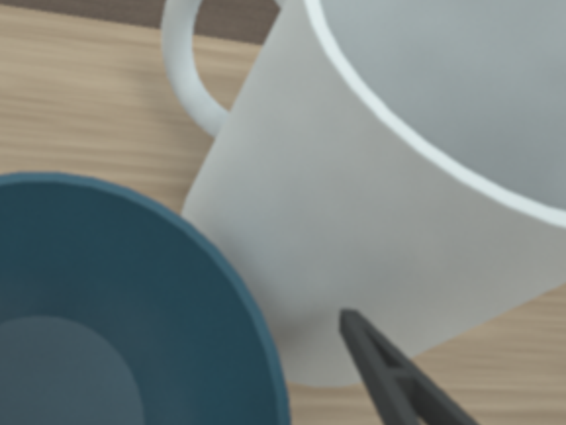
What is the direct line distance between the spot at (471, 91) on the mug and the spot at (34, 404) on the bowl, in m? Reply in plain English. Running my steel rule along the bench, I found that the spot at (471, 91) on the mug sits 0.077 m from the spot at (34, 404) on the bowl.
I'll go with the given 0.077 m.

